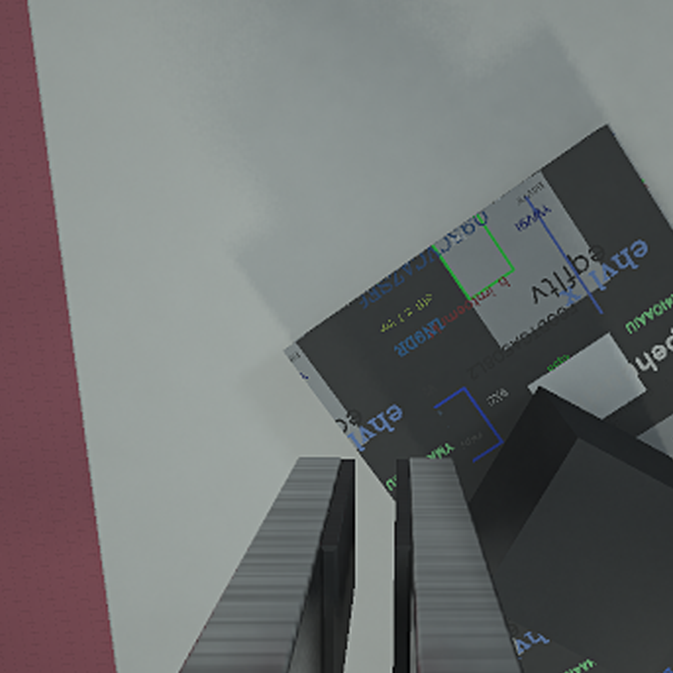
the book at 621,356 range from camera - 8 in
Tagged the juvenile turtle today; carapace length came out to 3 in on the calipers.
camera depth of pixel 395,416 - 8 in
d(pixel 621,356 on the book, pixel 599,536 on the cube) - 3 in
